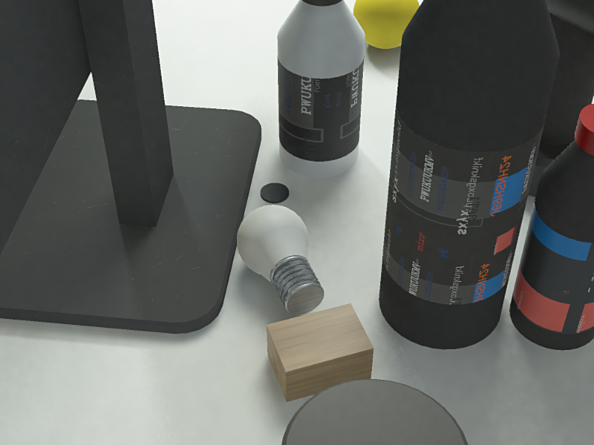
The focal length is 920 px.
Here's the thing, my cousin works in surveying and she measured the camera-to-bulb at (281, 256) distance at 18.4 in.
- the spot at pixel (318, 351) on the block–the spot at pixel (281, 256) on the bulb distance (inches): 2.3
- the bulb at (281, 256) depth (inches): 18.4
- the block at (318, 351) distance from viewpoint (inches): 17
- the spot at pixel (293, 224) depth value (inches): 18.8
